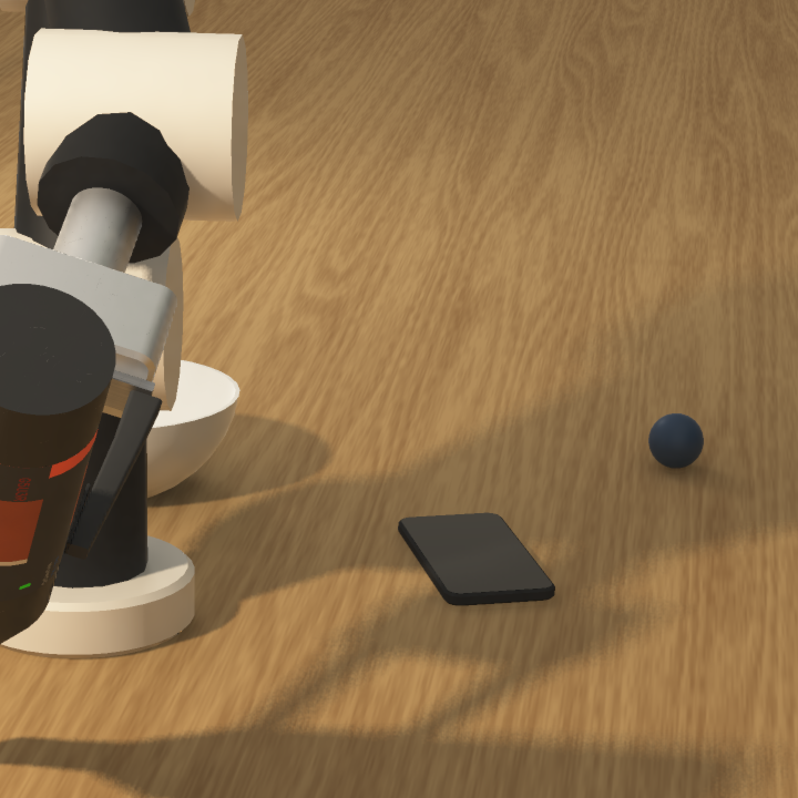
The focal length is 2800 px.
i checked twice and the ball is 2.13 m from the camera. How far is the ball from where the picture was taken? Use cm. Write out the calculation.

Depth ≈ 213.0 cm (your figure)
No estimate is needed, so the answer is 213.0 cm.
